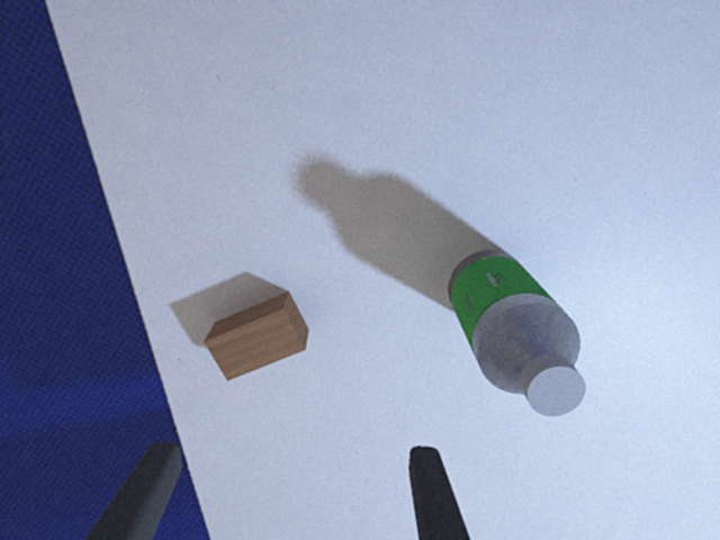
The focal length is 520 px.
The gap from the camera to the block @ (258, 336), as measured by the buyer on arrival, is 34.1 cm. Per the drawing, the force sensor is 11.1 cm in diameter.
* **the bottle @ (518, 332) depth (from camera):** 26.1 cm.
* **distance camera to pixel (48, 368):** 114.9 cm.
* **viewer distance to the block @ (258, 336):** 34.1 cm.
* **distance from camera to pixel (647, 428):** 40.7 cm.
